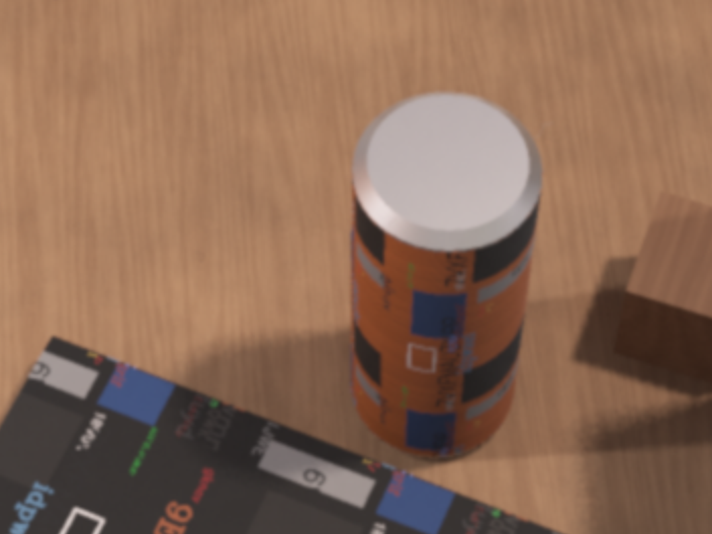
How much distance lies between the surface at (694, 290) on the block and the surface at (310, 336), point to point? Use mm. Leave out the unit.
128
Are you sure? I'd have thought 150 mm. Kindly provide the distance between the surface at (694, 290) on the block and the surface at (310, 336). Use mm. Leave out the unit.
128
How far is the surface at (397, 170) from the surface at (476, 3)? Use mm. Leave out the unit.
213
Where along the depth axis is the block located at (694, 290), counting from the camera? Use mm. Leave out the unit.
726
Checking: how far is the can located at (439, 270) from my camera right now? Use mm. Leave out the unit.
636
